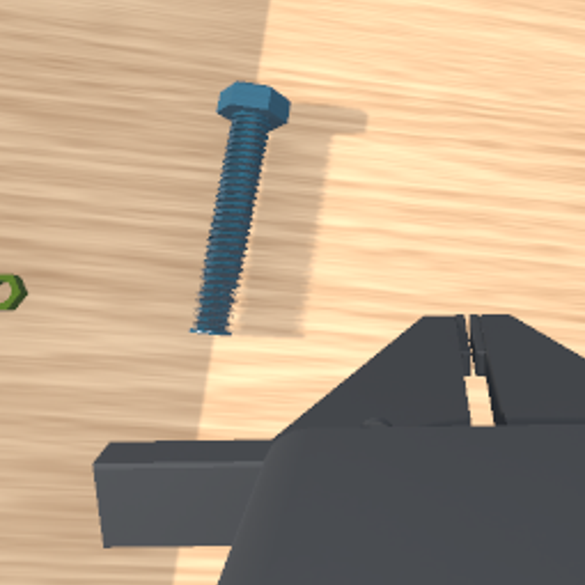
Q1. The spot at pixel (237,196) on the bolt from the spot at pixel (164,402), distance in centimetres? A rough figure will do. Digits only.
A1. 8

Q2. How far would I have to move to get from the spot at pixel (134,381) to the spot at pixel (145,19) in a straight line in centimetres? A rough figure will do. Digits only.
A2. 15

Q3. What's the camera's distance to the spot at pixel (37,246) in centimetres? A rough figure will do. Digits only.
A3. 26

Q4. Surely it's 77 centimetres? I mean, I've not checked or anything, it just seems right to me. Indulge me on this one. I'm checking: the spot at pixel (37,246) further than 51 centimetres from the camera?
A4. No

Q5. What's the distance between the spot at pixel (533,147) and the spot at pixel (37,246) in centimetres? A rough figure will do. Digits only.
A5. 21

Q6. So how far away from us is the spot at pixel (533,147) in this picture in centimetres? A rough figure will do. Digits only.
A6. 26

